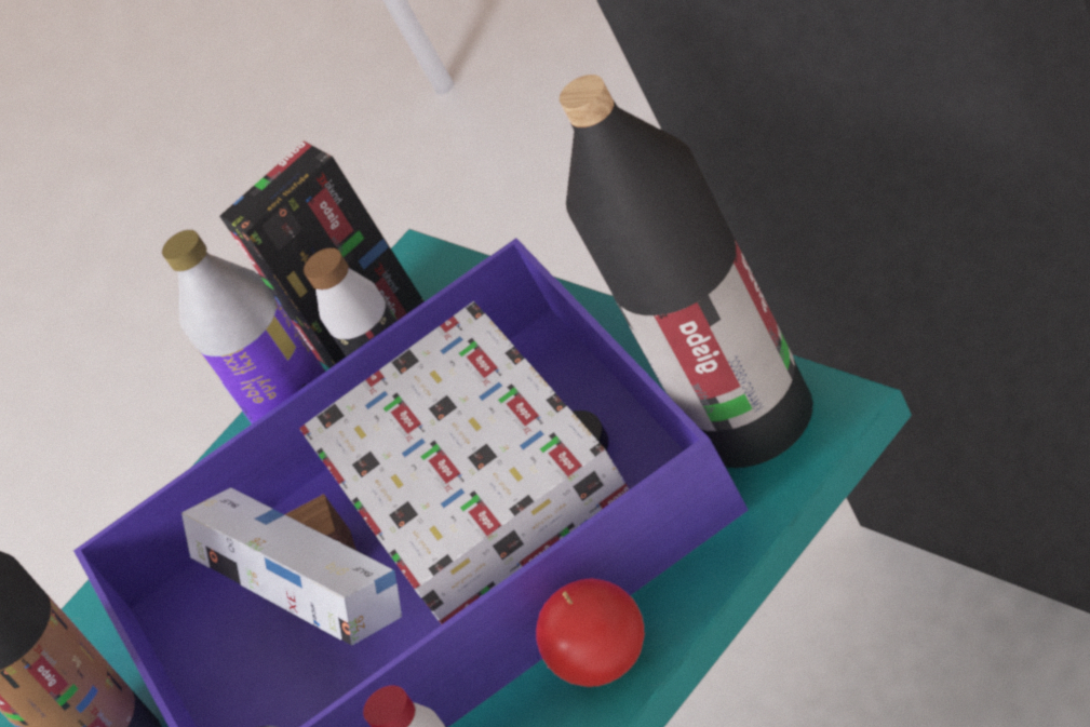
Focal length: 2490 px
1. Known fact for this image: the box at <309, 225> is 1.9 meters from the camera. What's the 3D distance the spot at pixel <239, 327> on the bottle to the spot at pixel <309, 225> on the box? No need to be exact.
About 0.1 meters.
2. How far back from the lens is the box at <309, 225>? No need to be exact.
1.9 meters.
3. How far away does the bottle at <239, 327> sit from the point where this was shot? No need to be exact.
About 1.8 meters.
